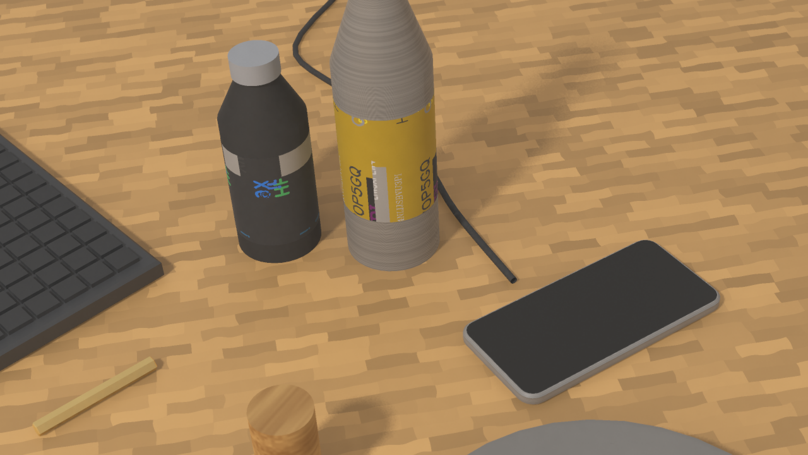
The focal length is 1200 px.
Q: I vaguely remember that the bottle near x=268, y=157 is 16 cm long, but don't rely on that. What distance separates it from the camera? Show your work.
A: Actual size: about 14.5 cm
Endpoints: (249, 40), (286, 261)
Size in the image = sqrt((286 - 249)^2 + (261 - 40)^2) = 224 px
Distance = focal length * actual size / size in the image = 1200 * 14.5 / 224 = 77.7 cm
